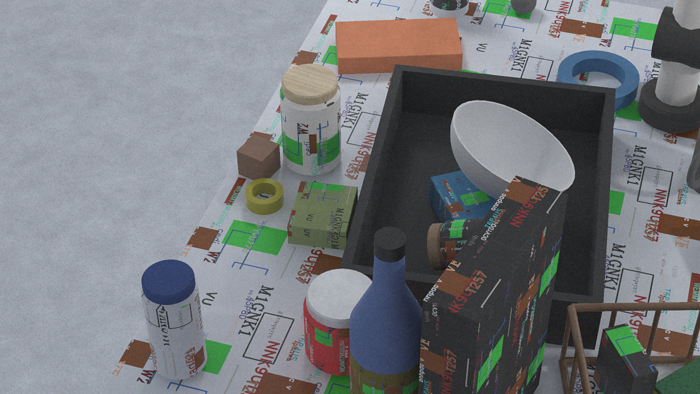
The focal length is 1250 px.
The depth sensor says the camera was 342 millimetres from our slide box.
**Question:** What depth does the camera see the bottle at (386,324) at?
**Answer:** The camera is 1195 millimetres from the bottle at (386,324).

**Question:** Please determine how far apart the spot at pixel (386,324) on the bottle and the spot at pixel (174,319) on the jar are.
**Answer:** It comes to 266 millimetres.

